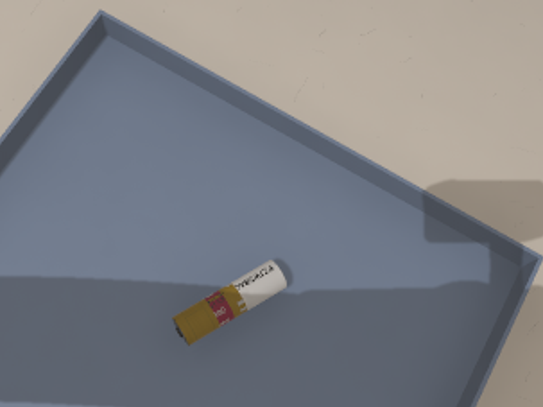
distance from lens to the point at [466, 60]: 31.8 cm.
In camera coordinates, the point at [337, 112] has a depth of 29.8 cm.
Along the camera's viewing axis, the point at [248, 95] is 27.6 cm out.
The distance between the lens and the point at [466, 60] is 31.8 cm.
